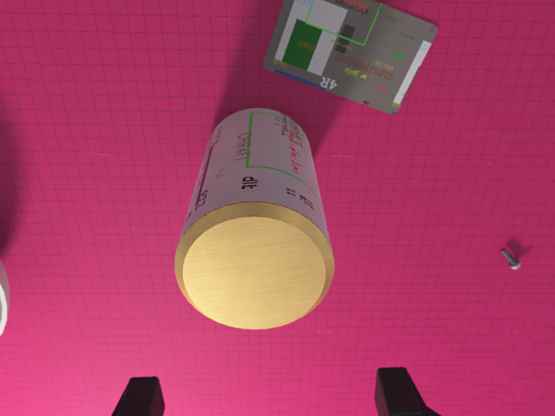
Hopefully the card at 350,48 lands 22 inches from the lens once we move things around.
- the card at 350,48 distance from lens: 10.1 inches
